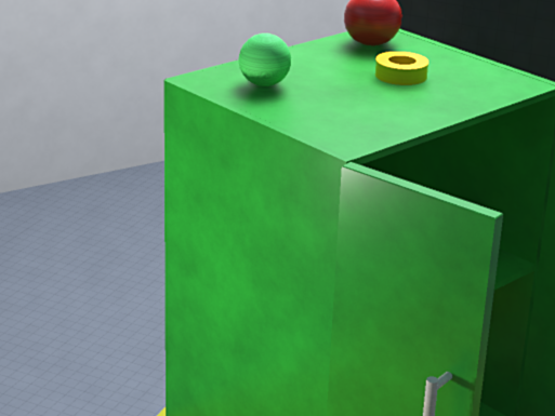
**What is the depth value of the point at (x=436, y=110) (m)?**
1.36

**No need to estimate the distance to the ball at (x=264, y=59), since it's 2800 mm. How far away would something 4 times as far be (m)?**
11.2

